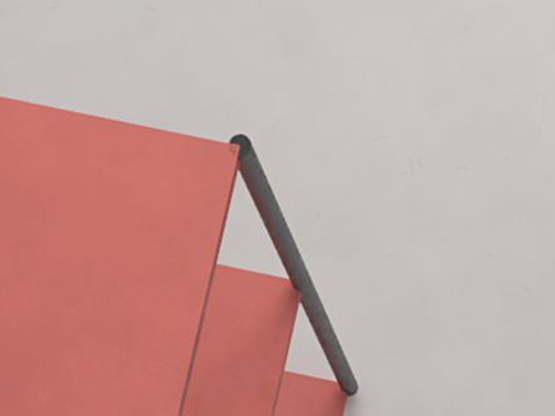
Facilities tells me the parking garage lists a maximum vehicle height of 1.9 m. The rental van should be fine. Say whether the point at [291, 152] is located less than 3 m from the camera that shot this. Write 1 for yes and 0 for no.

1

